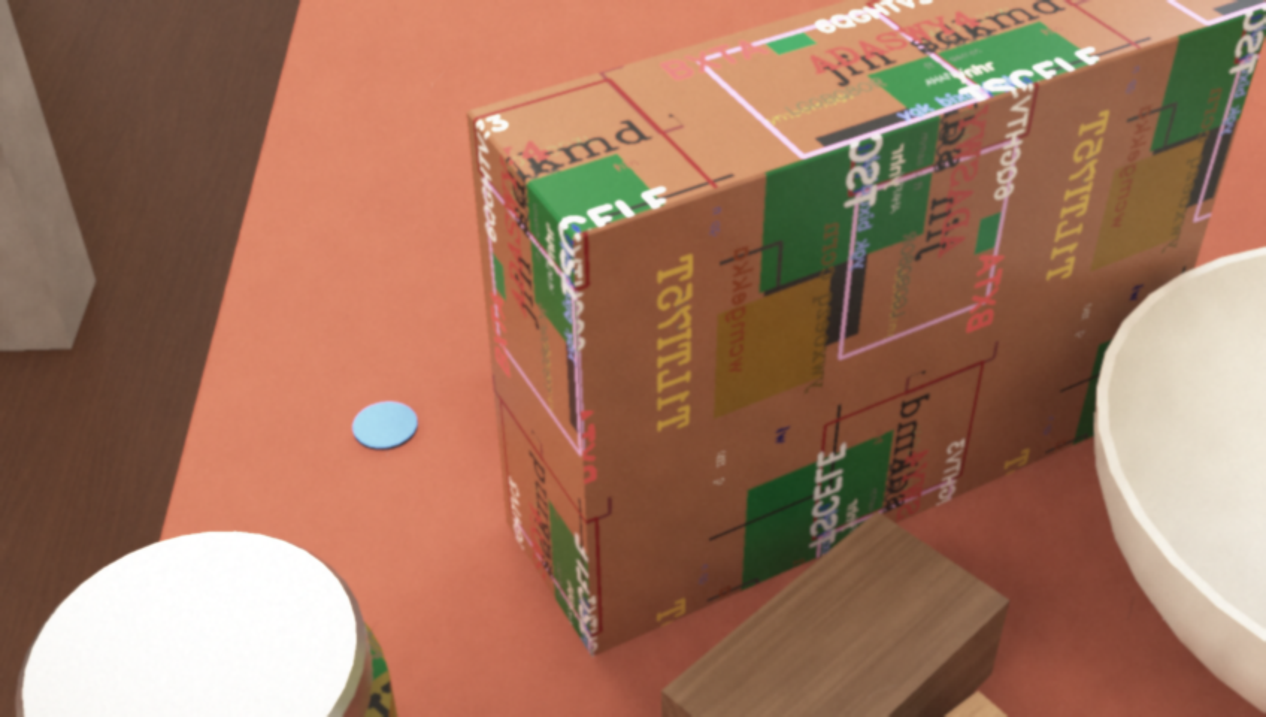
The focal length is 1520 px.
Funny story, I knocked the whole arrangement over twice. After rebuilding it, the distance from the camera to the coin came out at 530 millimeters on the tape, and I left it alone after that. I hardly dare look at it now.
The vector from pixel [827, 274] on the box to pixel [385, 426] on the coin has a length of 193 millimeters.
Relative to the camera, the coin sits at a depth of 530 millimeters.
